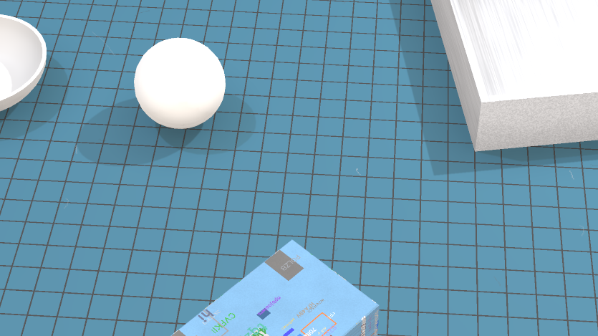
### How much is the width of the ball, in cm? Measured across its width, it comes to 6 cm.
6

